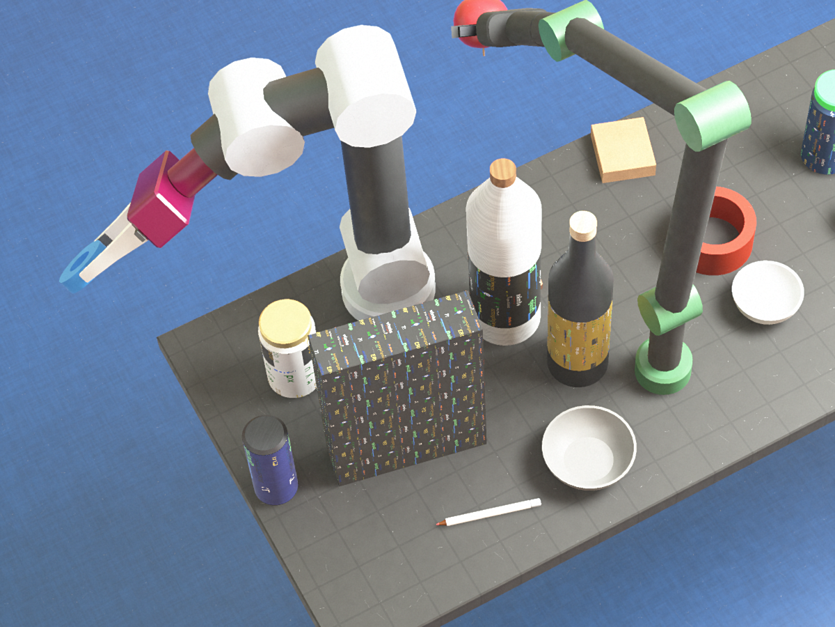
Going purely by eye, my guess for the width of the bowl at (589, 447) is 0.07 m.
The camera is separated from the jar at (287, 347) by 2.43 m.
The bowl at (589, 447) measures 0.11 m across.
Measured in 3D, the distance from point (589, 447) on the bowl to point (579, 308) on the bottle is 0.2 m.
